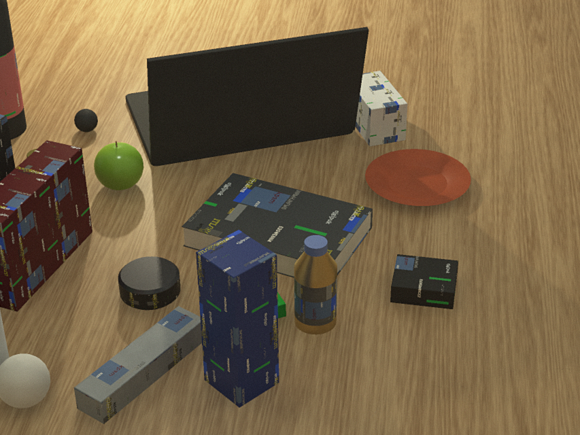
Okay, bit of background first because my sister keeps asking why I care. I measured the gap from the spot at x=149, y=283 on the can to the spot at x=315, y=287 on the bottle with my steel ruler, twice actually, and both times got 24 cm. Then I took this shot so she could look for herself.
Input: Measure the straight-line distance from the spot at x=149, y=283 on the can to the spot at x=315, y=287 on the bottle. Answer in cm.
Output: Using the given value, 24 cm.
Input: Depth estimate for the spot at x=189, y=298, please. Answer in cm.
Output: It's 163 cm away.
